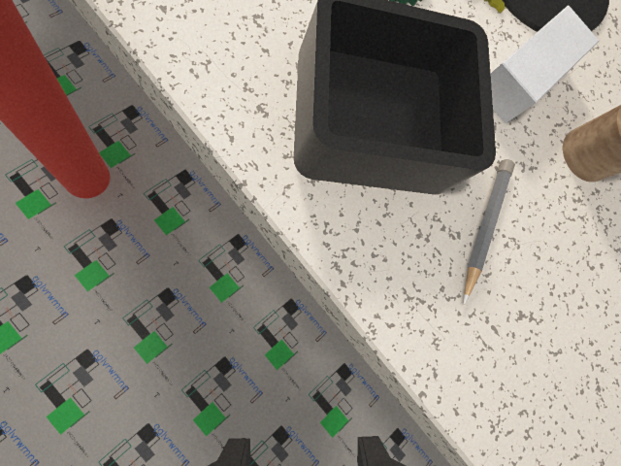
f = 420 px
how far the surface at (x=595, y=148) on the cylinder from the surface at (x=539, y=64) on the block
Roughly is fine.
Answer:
6 centimetres
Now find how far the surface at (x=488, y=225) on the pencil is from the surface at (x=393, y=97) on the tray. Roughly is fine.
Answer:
9 centimetres
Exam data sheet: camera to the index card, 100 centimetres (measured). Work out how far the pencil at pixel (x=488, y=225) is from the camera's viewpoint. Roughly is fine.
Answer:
23 centimetres
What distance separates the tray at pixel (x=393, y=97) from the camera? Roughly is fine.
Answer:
24 centimetres
